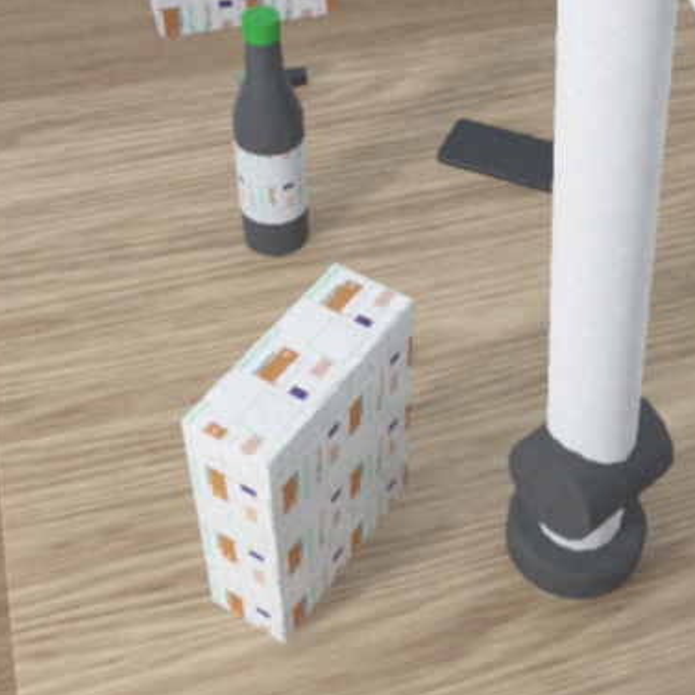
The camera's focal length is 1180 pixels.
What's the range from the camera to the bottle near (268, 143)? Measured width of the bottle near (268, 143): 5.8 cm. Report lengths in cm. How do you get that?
Real size ≈ 5.8 cm (from the question)
Edge pixels: (233, 134), (303, 128)
Apparent size = √((303 - 233)² + (134 - 128)²) = 70 px
Depth = focal length · real size / apparent size = 1180 · 5.8 / 70 = 97.8 cm
